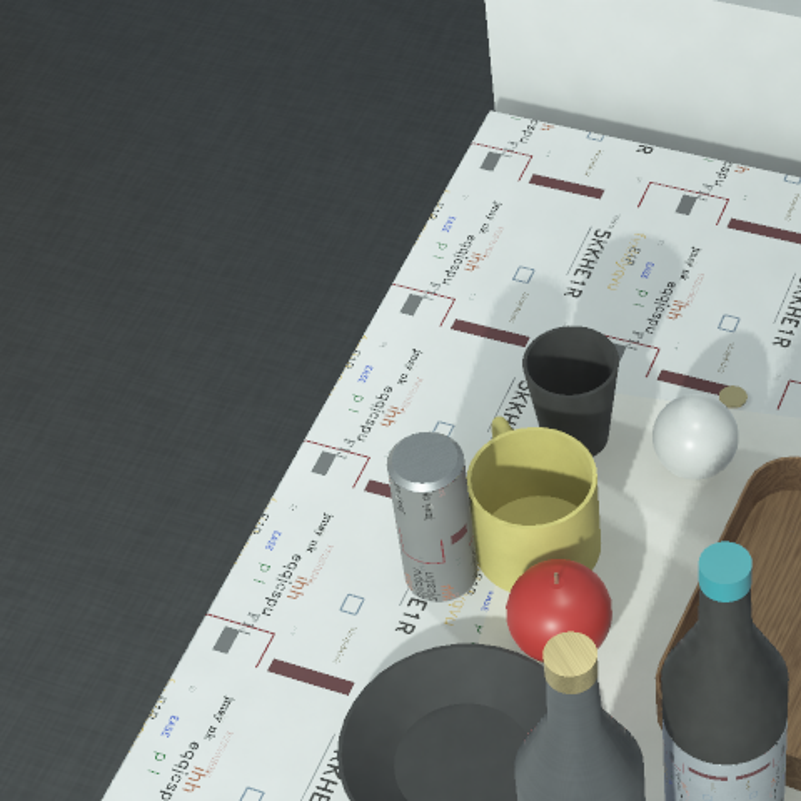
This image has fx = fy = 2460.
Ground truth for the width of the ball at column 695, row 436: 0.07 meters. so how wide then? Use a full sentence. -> Edge to edge, the ball at column 695, row 436 spans 0.07 meters.
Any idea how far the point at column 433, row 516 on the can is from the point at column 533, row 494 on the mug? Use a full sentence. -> The vector from the point at column 433, row 516 on the can to the point at column 533, row 494 on the mug has a length of 0.17 meters.
